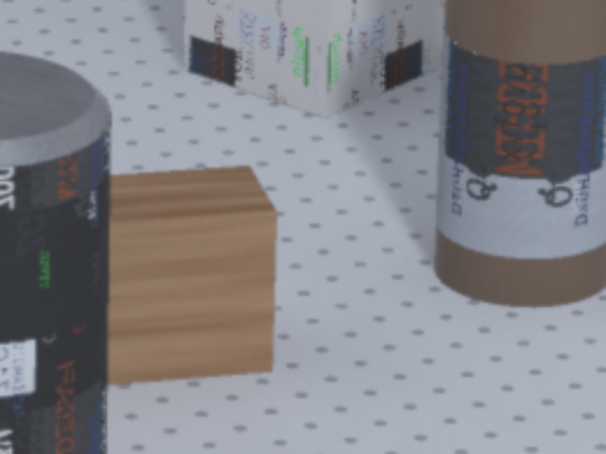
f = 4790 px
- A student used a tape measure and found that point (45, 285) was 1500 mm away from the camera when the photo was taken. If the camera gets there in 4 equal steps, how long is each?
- 375 mm
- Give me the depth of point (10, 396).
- 1510 mm
